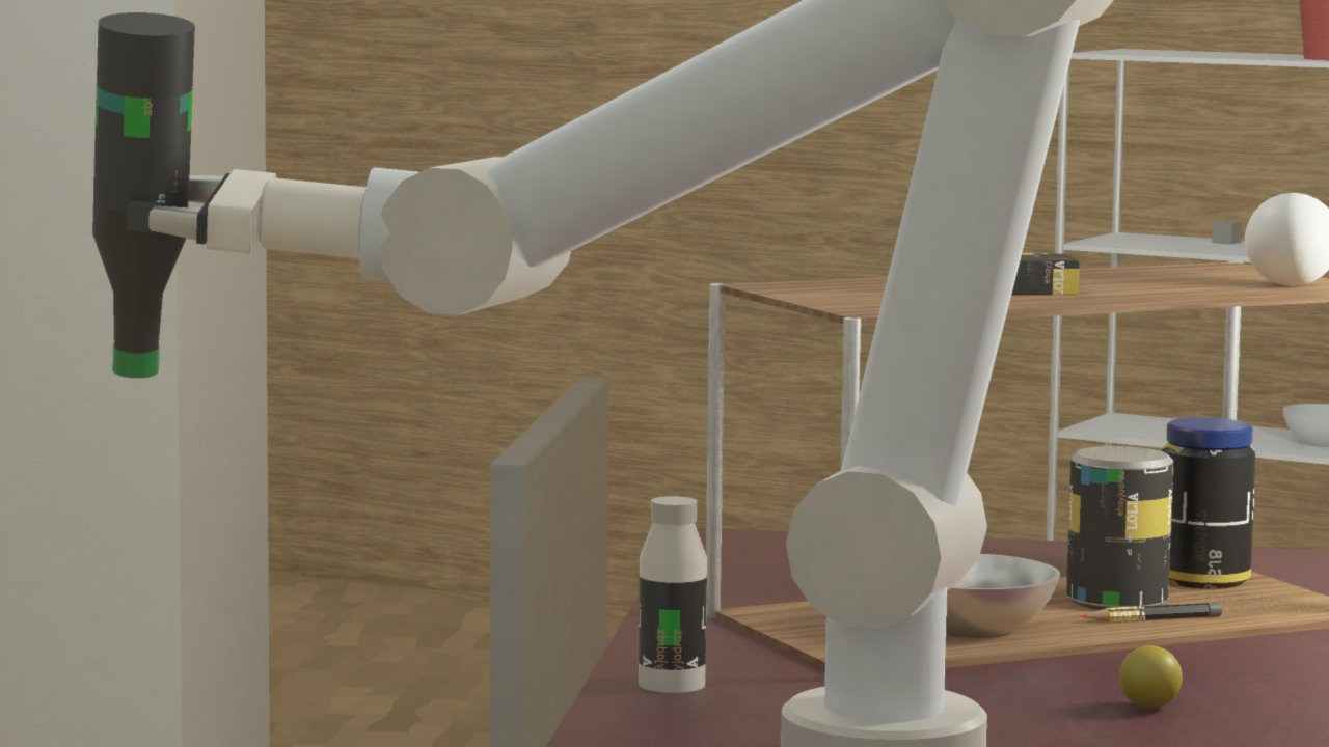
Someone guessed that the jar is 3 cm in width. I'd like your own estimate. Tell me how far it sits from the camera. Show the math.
True span ≈ 6.1 cm
Edges: (1172, 503), (1253, 503)
Span in the image = 1253 − 1172 = 81 px
Focal length ≈ 3100 px
Distance from the camera = focal length × true span / span in the image = 3100 × 6.1 / 81 = 233.5 cm
